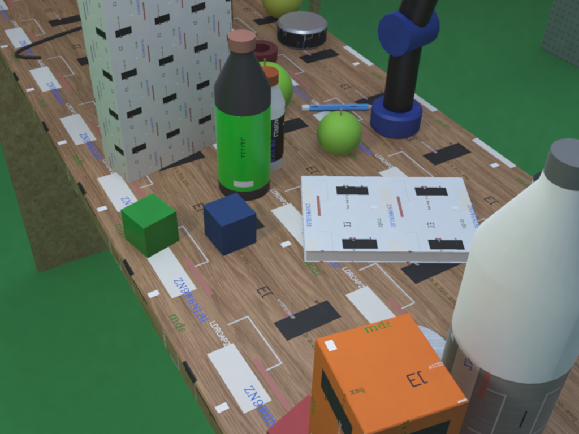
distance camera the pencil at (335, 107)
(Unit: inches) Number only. 39.9
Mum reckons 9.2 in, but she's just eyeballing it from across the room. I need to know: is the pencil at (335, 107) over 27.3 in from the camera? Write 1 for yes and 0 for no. 1
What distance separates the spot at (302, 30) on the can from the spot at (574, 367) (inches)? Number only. 27.7
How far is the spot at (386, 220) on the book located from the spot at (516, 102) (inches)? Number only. 75.8
